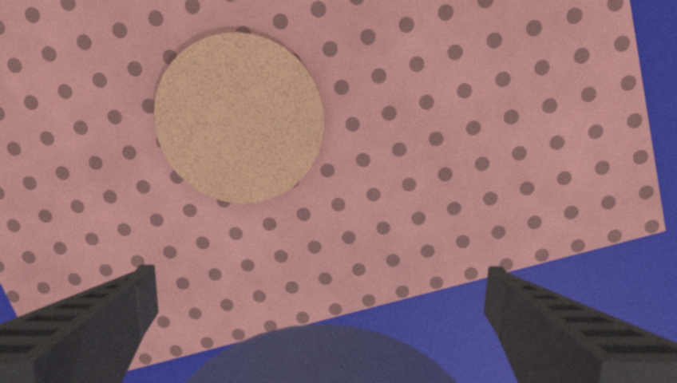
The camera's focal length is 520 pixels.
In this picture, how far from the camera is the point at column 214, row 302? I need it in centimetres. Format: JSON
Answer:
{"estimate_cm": 33.6}
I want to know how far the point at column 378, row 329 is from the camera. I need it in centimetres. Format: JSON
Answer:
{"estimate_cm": 34}
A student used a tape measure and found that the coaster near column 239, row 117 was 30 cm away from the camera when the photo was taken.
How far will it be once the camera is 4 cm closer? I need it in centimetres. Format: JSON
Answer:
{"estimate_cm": 26}
